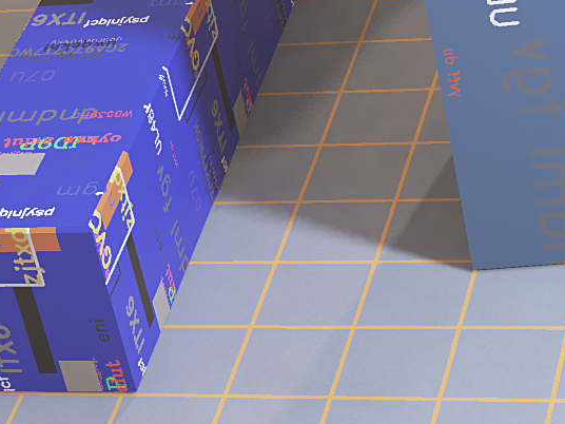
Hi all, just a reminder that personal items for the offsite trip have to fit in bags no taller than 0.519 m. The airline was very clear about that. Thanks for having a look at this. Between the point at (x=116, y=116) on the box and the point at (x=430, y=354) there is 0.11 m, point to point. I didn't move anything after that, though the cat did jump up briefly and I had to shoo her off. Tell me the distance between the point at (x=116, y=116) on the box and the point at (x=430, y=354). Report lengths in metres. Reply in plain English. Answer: The straight-line distance between the point at (x=116, y=116) on the box and the point at (x=430, y=354) is 0.11 m.
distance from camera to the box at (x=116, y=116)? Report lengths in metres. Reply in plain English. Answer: Relative to the camera, the box at (x=116, y=116) sits at a depth of 0.668 m.
